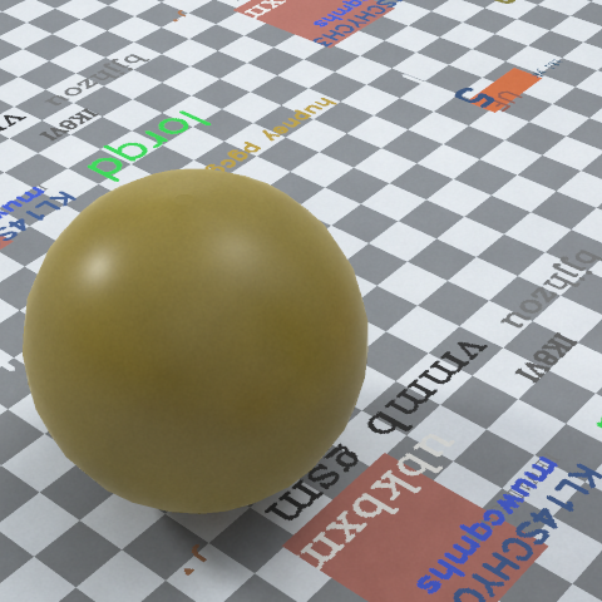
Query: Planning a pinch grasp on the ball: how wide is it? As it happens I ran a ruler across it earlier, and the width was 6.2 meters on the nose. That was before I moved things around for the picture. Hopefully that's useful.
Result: About 0.07 meters, going by the photo. Is 6.2 meters a typo?
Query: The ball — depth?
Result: 0.261 meters
